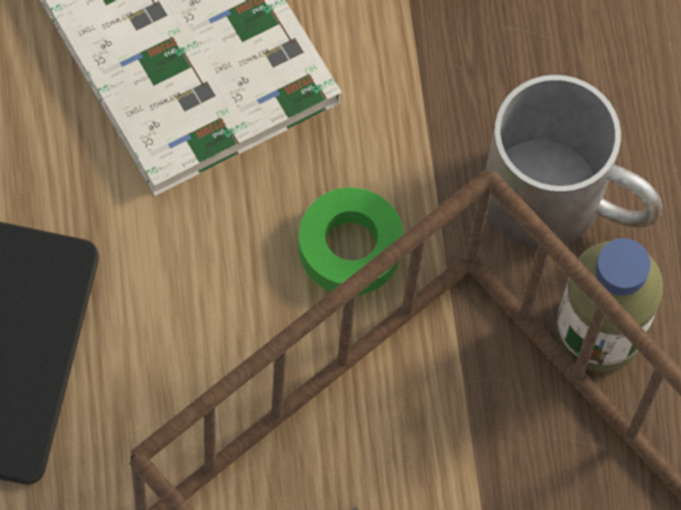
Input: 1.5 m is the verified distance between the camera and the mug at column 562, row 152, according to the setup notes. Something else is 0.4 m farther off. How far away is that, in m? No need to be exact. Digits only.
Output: 1.9
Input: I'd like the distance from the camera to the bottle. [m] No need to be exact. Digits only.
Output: 1.4
